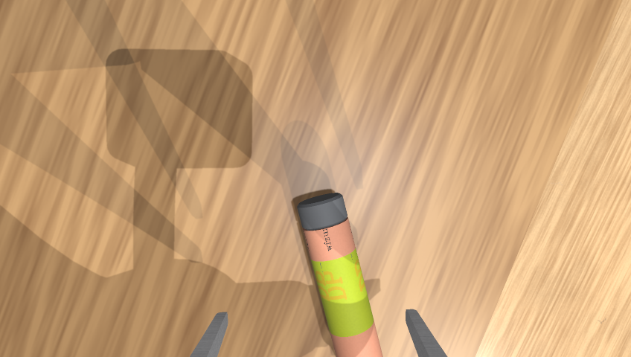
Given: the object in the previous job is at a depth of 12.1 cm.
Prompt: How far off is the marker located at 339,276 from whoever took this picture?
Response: 14.1 cm

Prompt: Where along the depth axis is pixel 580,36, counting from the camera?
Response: 16.4 cm

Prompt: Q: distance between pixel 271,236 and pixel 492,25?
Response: 13.1 cm

